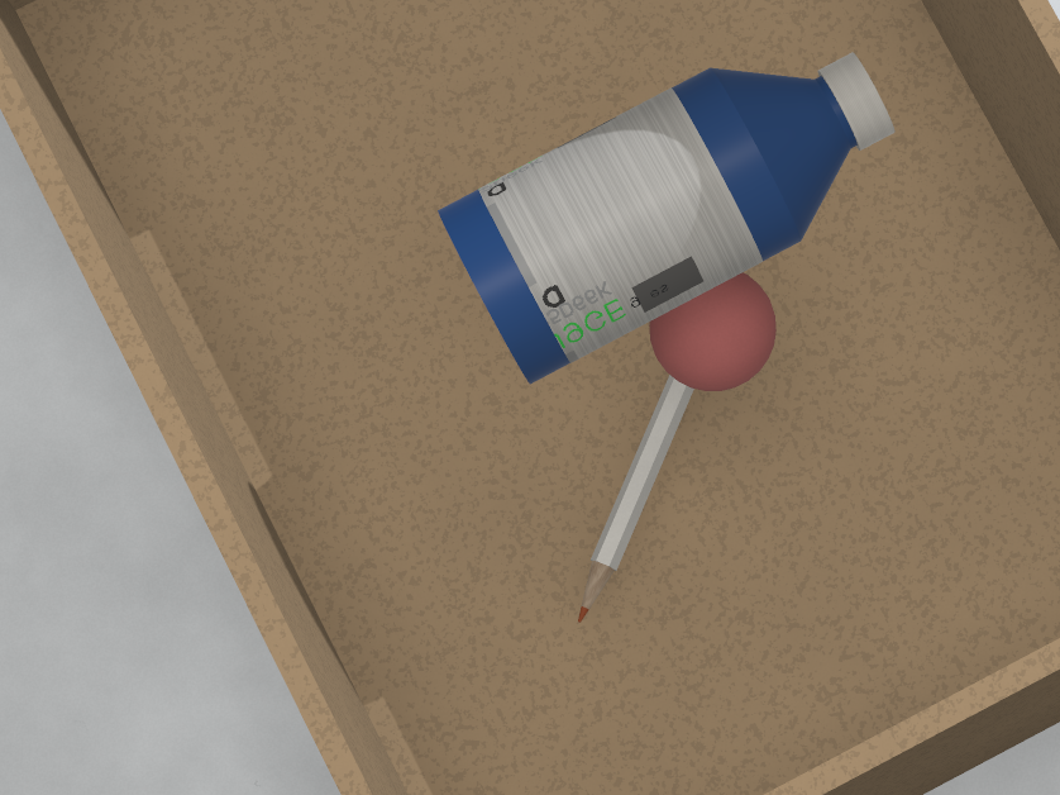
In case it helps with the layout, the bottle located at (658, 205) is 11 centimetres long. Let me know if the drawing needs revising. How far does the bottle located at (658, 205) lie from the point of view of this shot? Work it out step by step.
True size = 11.0 cm (as stated)
Edge pixels: (481, 298), (875, 91)
Size in pixels = √((875 - 481)² + (298 - 91)²) = 445 px
Focal length ≈ 3920 px
Depth = focal length × true size / size in pixels = 3920 × 11.0 / 445 = 96.9 cm
